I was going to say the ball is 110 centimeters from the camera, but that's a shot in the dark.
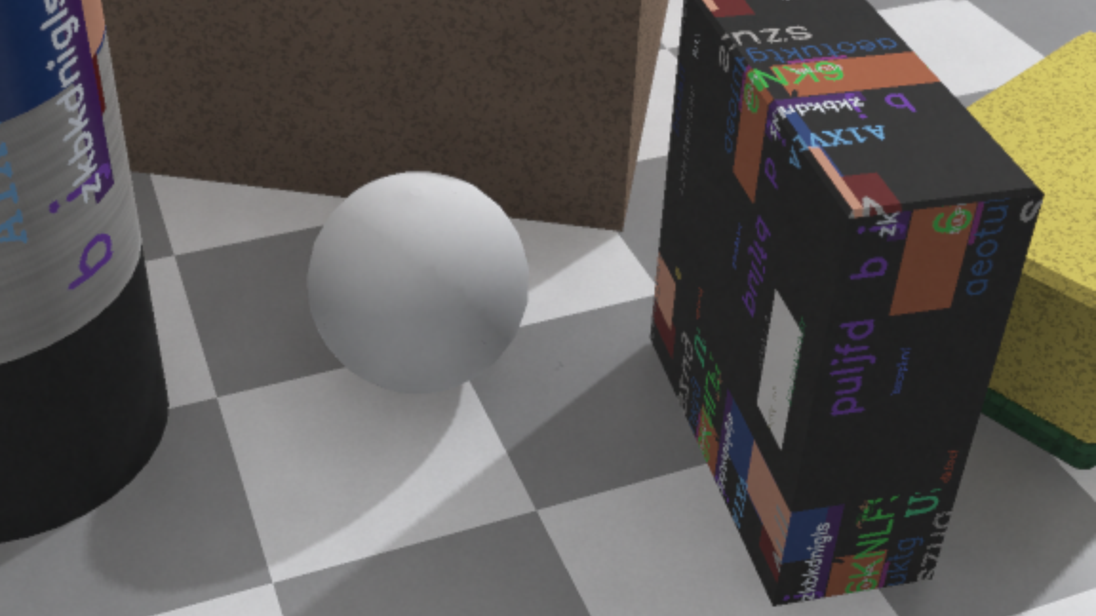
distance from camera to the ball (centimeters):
25.1
